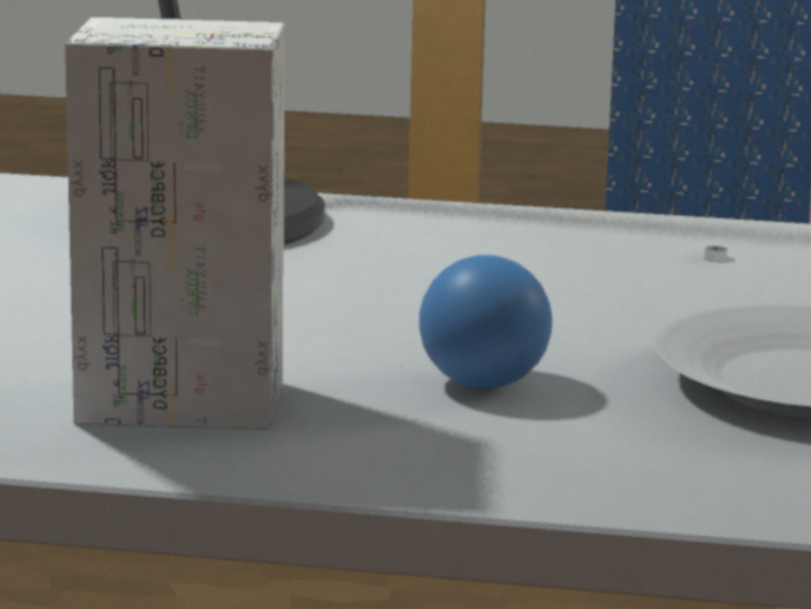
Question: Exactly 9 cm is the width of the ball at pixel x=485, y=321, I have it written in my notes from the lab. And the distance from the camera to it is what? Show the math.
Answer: True size = 9.0 cm (your figure)
Edge pixels: (438, 275), (532, 368)
Apparent size = √((532 - 438)² + (368 - 275)²) = 132 px
Focal length ≈ 2110 px
Distance = focal length · true size / apparent size = 2110 · 9.0 / 132 = 143.9 cm
